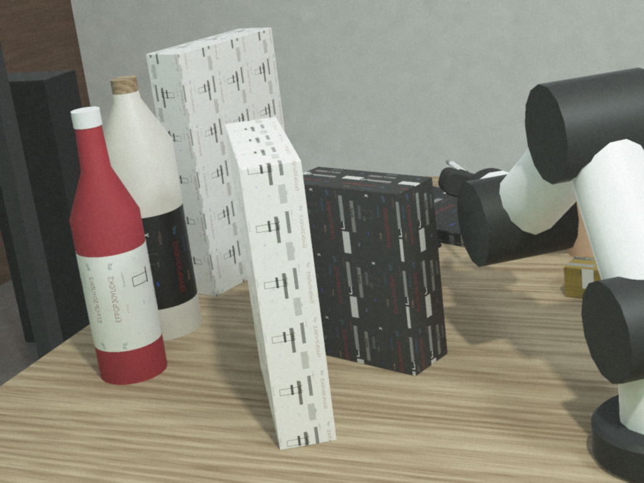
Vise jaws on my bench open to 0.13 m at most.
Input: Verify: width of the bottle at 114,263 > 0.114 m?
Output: Nope
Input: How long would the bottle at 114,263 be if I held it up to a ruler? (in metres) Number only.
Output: 0.306
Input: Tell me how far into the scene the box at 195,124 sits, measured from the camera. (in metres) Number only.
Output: 1.359
